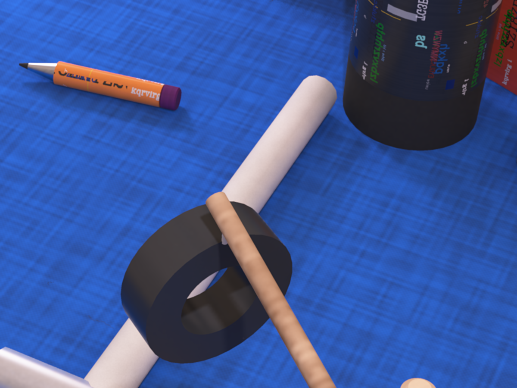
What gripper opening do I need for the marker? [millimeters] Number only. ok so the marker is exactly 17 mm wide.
17
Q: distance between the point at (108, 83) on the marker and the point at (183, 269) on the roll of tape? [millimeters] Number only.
511
